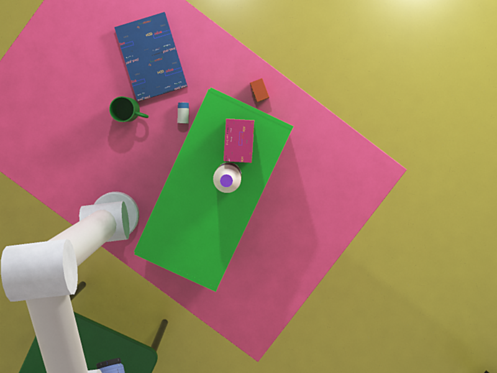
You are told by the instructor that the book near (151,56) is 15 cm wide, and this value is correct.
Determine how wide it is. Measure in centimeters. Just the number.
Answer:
15
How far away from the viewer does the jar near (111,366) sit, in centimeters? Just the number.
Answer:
191
